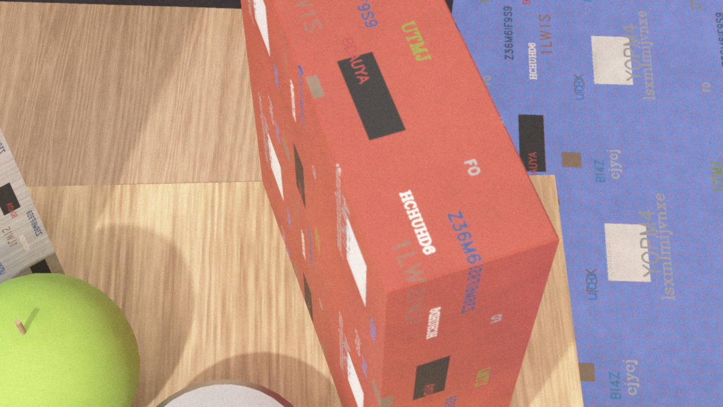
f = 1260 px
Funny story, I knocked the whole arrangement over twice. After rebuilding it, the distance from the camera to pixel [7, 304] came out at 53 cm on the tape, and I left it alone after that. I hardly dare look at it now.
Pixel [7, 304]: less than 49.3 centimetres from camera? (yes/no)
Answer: no
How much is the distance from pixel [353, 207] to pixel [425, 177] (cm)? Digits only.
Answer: 2.5
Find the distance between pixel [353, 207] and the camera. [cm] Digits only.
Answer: 39.5
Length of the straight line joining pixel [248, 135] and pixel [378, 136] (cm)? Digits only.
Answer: 26.5
